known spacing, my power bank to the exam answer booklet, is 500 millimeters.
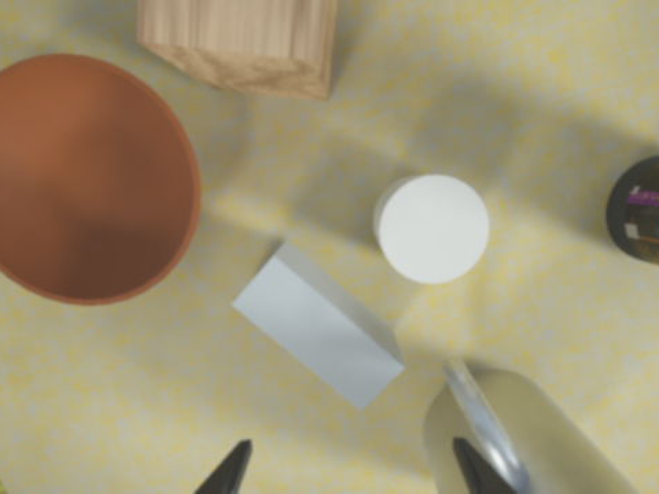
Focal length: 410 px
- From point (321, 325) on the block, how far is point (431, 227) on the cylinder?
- 64 millimeters
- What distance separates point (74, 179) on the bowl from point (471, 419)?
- 214 millimeters
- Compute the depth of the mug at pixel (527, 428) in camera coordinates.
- 171 millimeters
